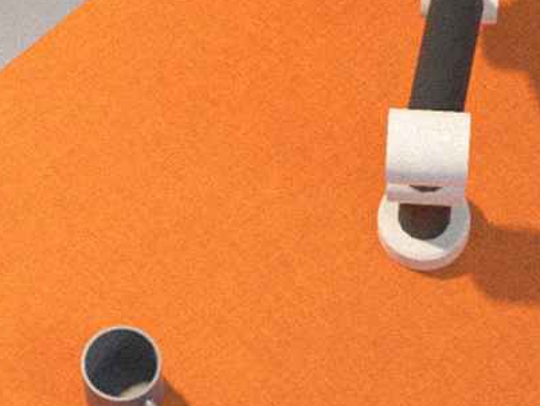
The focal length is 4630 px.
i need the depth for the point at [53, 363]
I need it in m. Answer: roughly 4.49m
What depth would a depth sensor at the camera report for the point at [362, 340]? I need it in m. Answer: roughly 4.49m
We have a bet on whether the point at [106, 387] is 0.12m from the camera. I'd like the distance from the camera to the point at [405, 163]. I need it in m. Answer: roughly 4.21m
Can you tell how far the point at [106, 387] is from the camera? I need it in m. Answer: roughly 4.47m
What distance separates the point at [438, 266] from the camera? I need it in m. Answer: roughly 4.51m
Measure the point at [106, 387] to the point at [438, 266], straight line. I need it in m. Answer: roughly 0.34m
